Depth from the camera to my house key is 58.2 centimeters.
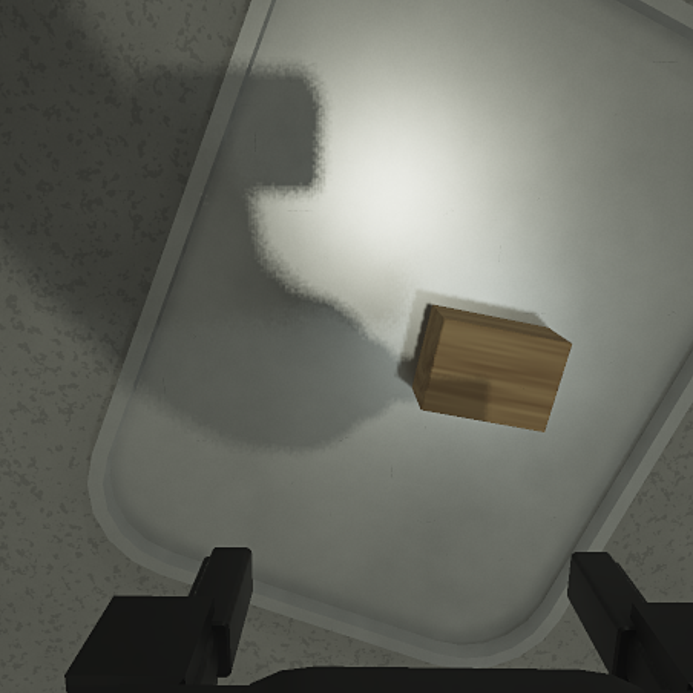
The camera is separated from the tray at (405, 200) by 24.6 centimeters.
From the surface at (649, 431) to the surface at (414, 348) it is 11.2 centimeters.
